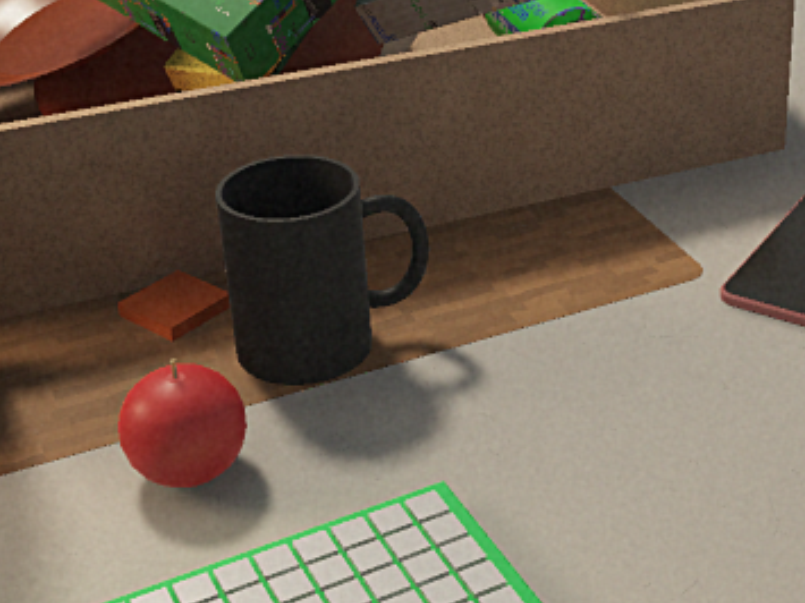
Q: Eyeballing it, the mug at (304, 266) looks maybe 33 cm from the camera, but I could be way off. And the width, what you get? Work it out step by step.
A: Depth ≈ 84.1 cm
Endpoints: (228, 278), (426, 252)
Span in the image = √((426 - 228)² + (278 - 252)²) = 200 px
Focal length ≈ 1520 px
Actual span = depth × span in the image / focal length = 84.1 × 200 / 1520 = 11.1 cm
